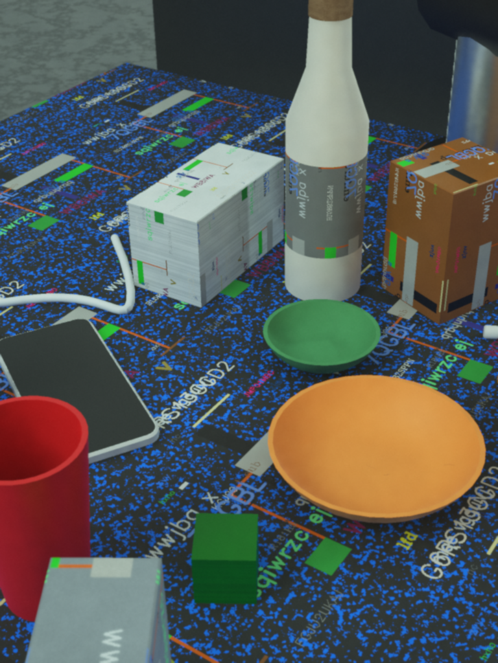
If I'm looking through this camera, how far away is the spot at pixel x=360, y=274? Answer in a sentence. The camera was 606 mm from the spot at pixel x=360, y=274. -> The camera is 606 mm from the spot at pixel x=360, y=274.
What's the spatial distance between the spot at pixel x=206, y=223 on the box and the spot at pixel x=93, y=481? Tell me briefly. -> 172 mm
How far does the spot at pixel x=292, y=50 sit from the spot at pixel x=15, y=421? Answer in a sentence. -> It comes to 598 mm.
